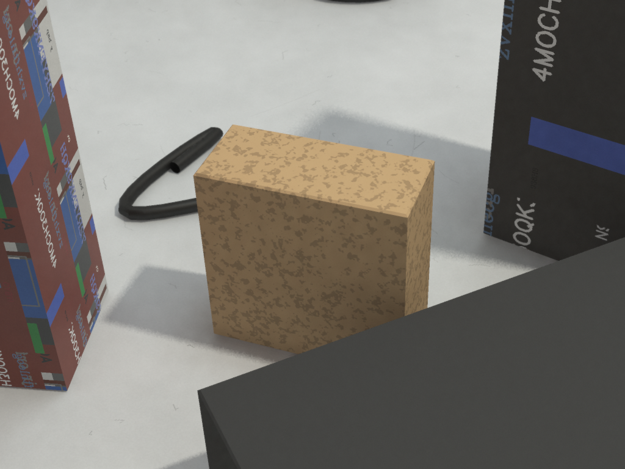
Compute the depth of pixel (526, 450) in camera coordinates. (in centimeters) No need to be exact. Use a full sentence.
In camera coordinates, pixel (526, 450) has a depth of 31 centimeters.

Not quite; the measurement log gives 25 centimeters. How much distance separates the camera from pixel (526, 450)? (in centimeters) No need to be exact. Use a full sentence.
The distance between the lens and pixel (526, 450) is 25 centimeters.

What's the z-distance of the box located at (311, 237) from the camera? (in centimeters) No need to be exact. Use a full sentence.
Along the camera's viewing axis, the box located at (311, 237) is 30 centimeters out.

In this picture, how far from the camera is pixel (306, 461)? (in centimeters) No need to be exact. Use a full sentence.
The distance between the lens and pixel (306, 461) is 25 centimeters.

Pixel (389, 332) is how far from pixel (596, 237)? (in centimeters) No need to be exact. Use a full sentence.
Measured in 3D, the distance from pixel (596, 237) to pixel (389, 332) is 10 centimeters.

